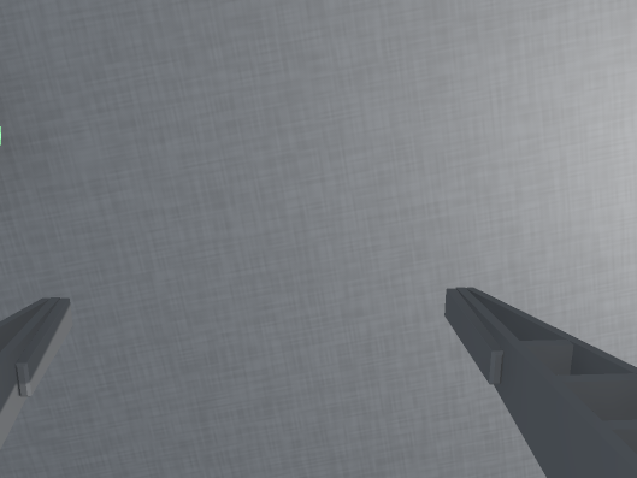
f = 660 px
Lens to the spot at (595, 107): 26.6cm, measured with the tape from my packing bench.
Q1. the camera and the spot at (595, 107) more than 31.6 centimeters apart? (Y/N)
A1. N

